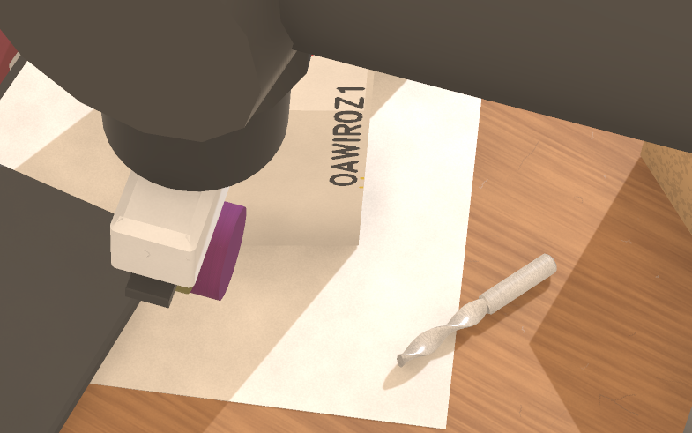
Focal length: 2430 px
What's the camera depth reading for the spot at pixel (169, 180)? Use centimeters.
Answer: 82
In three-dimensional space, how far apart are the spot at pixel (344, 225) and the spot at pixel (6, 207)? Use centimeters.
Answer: 15.3
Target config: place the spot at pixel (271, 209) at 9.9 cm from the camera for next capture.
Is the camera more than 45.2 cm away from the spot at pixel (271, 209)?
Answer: Yep.
